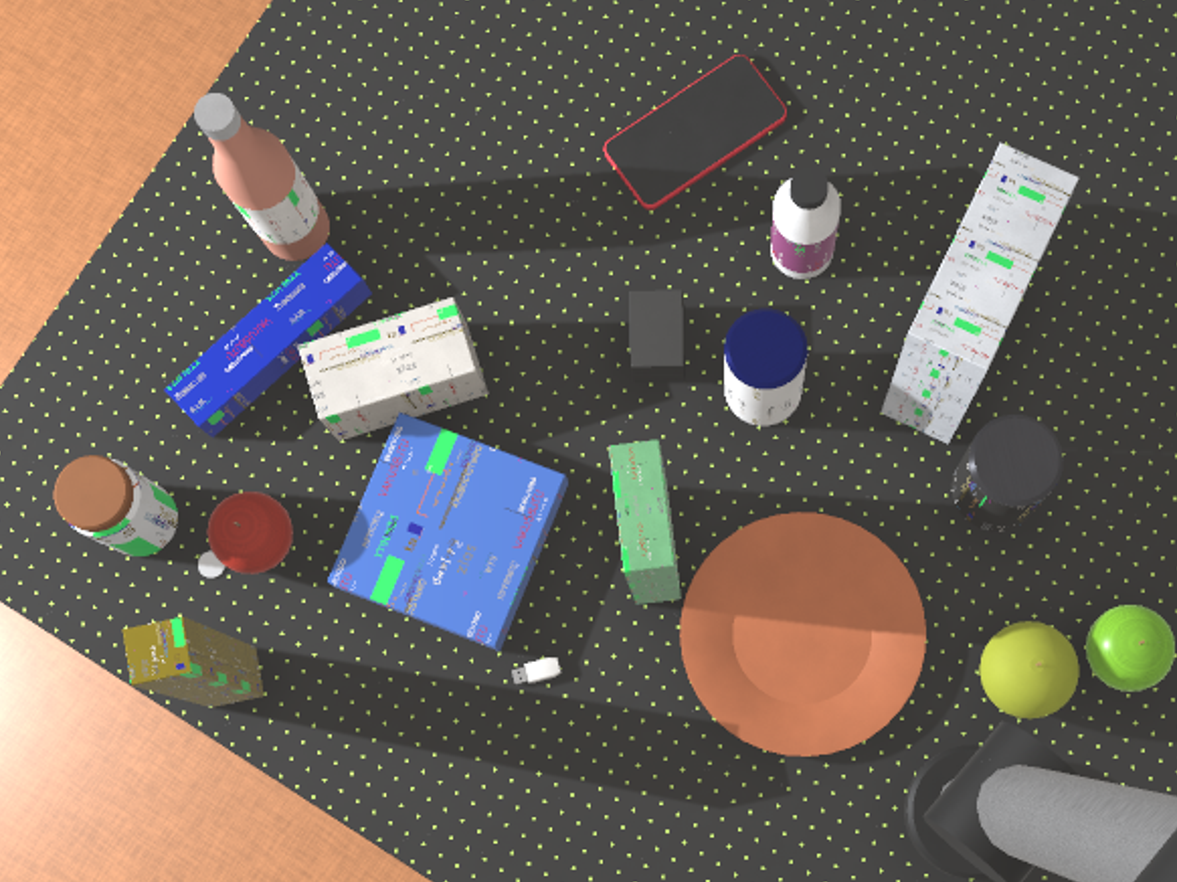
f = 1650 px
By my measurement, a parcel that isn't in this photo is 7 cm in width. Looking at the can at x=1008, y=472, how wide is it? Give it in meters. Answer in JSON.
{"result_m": 0.07}
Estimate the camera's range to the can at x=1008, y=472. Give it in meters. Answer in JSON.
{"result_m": 1.29}
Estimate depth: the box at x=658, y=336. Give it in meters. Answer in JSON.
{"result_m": 1.38}
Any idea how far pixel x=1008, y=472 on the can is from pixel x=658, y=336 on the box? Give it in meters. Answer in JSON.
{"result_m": 0.31}
